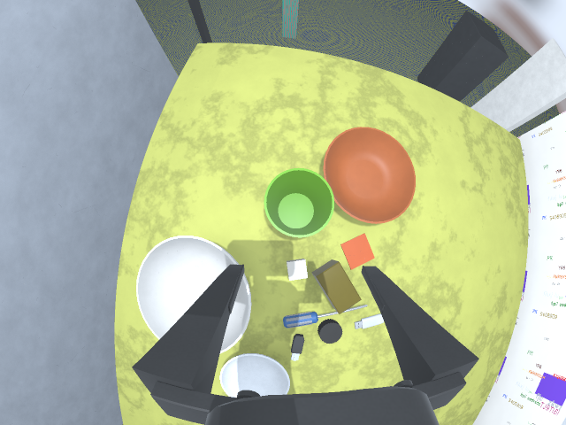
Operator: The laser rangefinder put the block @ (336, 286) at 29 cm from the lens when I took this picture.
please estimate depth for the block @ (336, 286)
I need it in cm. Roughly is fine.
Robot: 29 cm
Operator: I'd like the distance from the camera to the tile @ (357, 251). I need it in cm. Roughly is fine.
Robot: 34 cm
